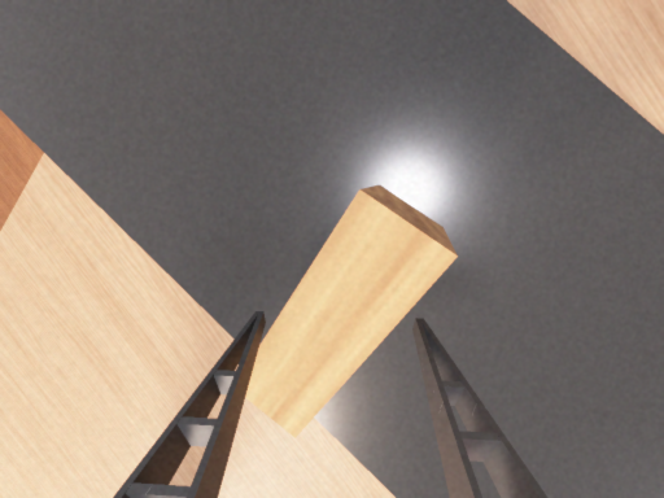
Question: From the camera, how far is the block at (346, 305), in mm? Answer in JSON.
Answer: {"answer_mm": 98}

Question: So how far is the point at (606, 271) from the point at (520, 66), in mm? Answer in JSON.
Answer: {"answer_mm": 92}

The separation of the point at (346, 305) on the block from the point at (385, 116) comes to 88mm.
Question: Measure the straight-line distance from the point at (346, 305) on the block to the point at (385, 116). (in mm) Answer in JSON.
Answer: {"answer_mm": 88}

